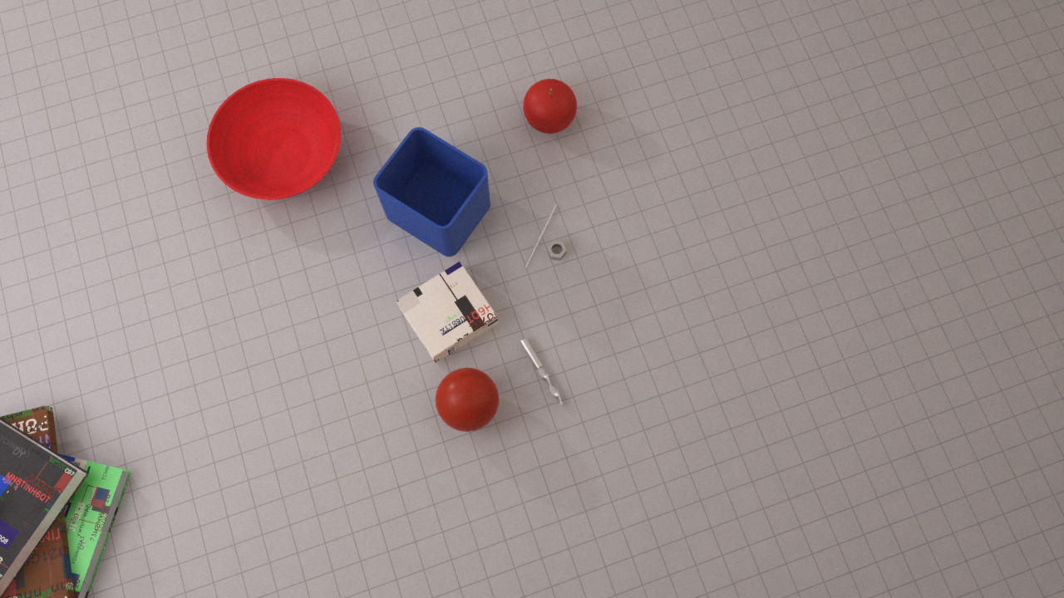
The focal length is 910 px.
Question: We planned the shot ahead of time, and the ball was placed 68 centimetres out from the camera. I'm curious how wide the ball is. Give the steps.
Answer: Depth: about 68.0 cm, as given
Edge pixels: (435, 399), (498, 399)
Apparent span = 498 - 435 = 63 px
Physical span = depth * apparent span / focal length = 68.0 * 63 / 910 = 4.7 cm
